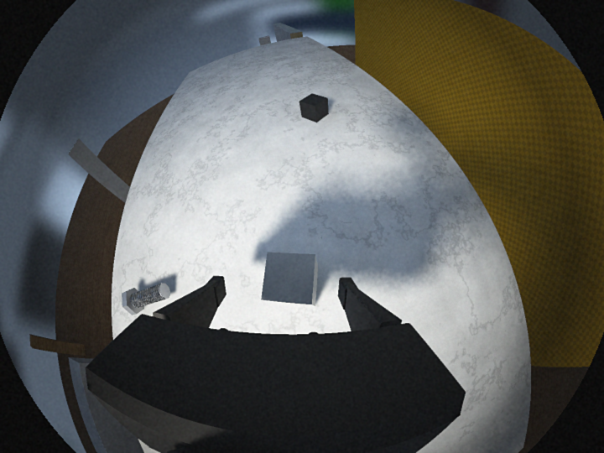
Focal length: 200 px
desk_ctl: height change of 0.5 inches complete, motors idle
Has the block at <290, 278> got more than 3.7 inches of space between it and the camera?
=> yep
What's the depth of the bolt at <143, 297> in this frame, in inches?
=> 6.8 inches
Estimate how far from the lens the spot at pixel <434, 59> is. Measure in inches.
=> 13.2 inches
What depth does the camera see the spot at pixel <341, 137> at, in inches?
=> 10.3 inches
